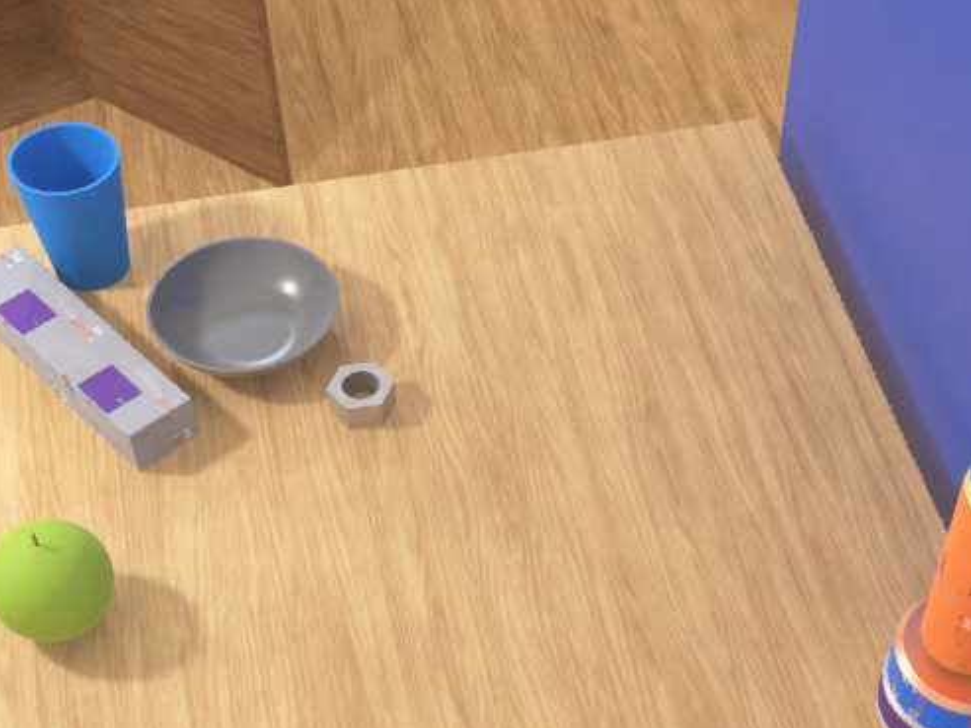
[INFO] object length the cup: 0.11 metres
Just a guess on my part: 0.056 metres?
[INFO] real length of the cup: 0.11 metres
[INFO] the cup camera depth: 1.173 metres
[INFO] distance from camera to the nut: 1.179 metres
